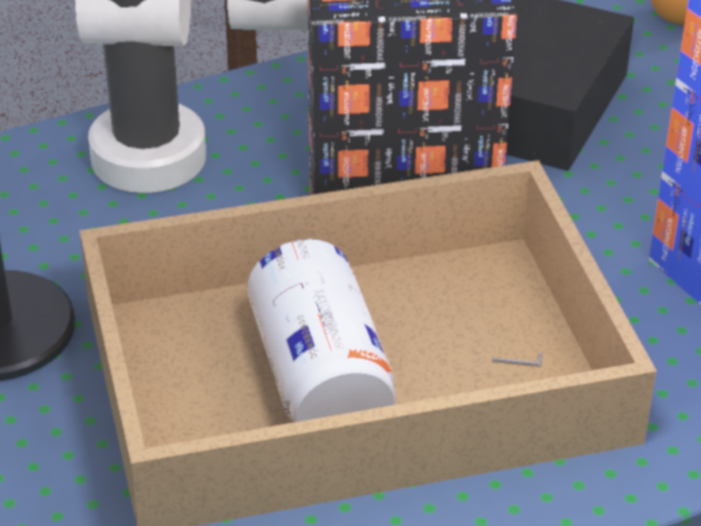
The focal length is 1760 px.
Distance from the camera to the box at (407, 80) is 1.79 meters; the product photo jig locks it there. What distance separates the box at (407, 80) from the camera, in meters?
1.79
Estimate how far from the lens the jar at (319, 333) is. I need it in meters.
1.62
